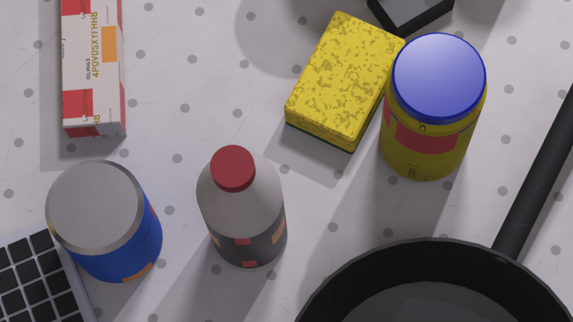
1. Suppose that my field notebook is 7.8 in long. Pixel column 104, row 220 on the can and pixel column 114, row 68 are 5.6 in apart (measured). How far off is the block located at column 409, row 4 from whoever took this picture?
approx. 32.2 in
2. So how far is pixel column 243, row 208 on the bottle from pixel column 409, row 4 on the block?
approx. 9.2 in
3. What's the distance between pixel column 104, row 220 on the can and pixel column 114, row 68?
5.6 in
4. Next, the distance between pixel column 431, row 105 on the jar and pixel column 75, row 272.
approx. 10.8 in
